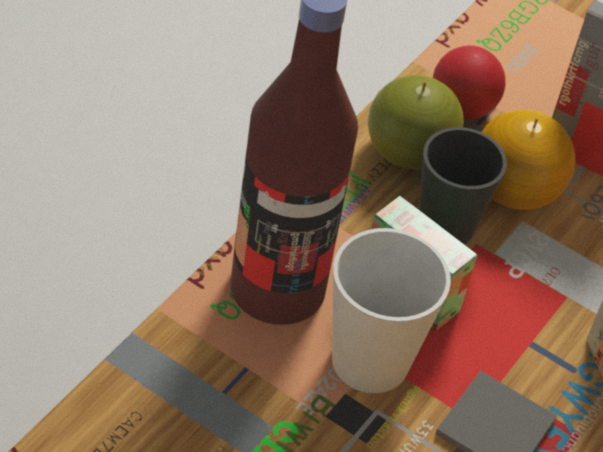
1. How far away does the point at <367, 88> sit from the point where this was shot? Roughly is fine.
227 cm
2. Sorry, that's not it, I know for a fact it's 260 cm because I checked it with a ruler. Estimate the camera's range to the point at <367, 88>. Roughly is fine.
260 cm
